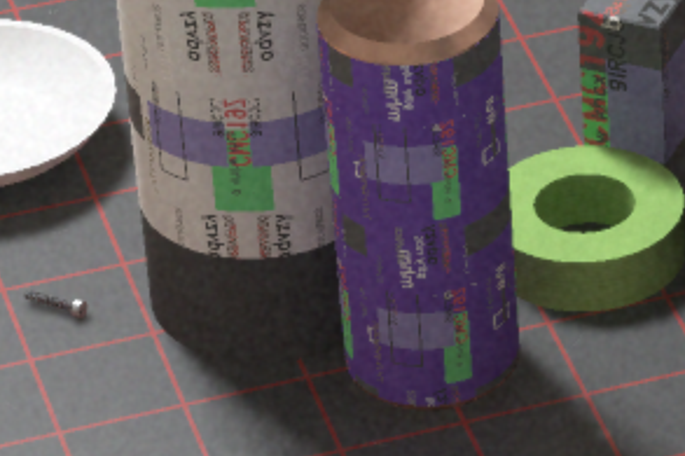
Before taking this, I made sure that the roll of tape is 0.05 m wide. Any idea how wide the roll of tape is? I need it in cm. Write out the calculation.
Real span = 5.0 cm (given)
There's nothing to calculate: the width is 5.0 cm.
